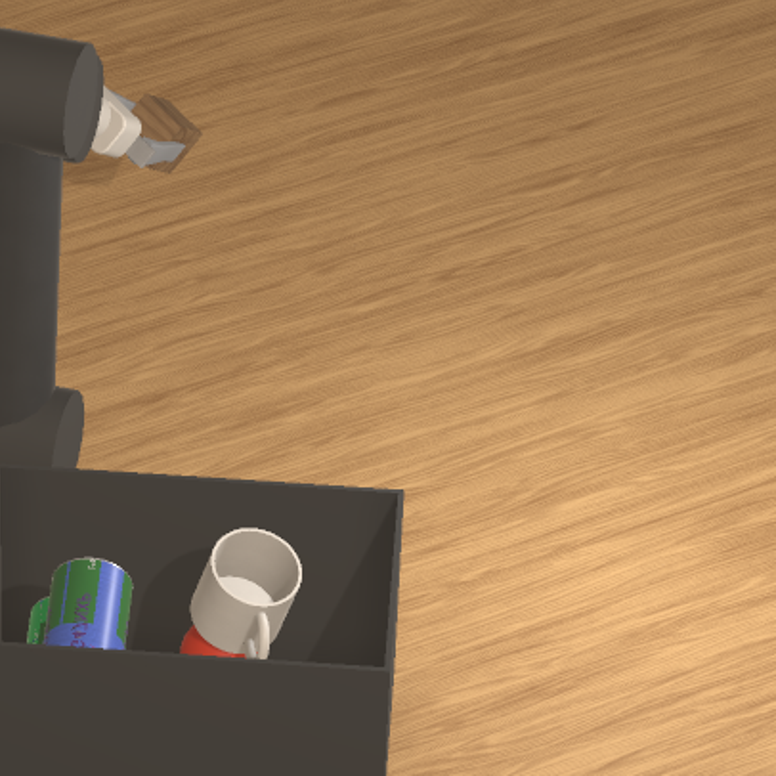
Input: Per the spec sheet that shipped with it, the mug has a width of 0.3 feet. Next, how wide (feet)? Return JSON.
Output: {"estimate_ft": 0.3}
